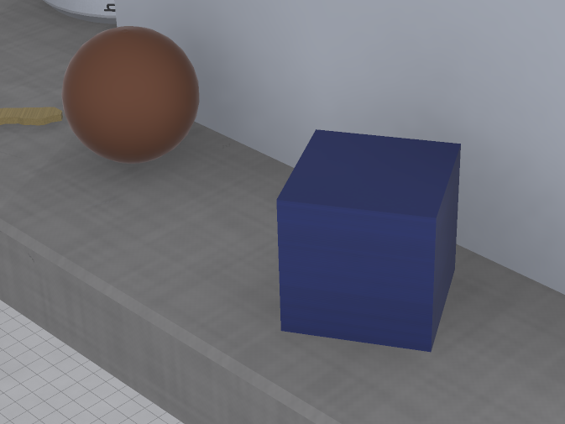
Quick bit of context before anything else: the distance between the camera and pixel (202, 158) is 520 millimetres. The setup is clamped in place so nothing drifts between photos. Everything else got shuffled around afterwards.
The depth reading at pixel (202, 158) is 520 millimetres.
